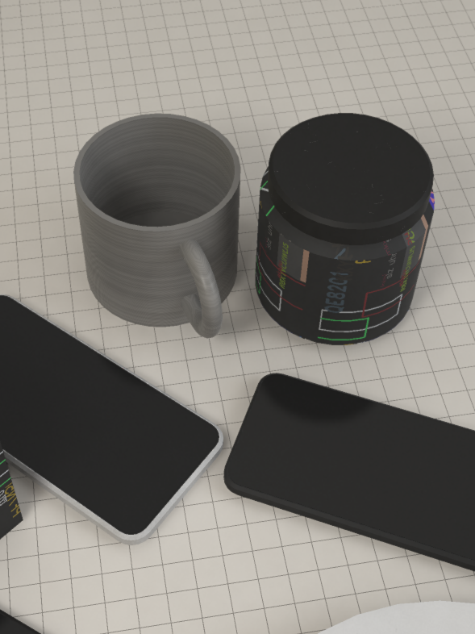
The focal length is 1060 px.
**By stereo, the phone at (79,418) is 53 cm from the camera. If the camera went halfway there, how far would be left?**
26.5 cm

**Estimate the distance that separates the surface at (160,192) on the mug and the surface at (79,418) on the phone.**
15.1 cm

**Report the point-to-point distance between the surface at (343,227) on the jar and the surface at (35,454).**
18.4 cm

